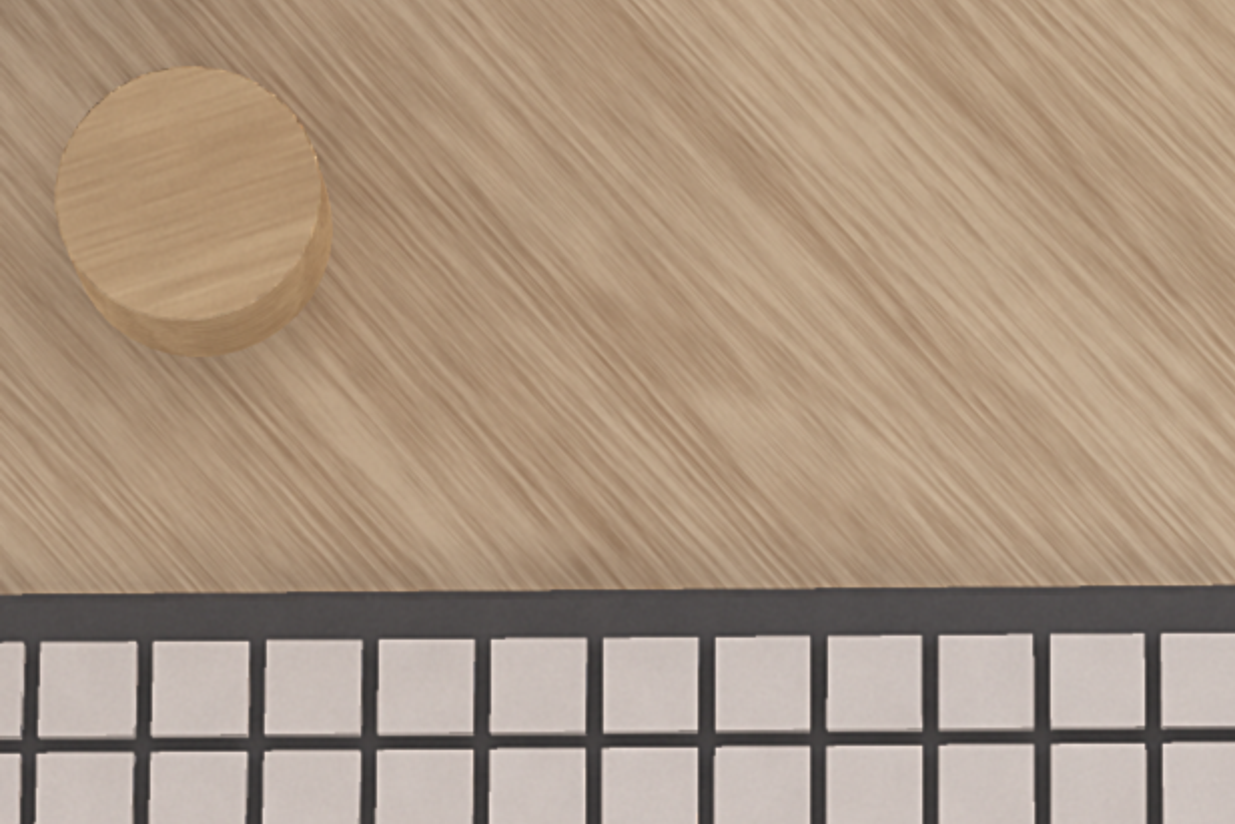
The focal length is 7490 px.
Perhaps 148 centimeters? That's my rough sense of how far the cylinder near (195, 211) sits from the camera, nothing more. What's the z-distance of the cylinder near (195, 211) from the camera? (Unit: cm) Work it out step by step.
True size ≈ 4.5 cm
Edges: (72, 263), (316, 159)
Size in the image = √((316 − 72)² + (263 − 159)²) = 265 px
Depth = focal length × true size ÷ size in the image = 7490 × 4.5 ÷ 265 = 127.2 cm
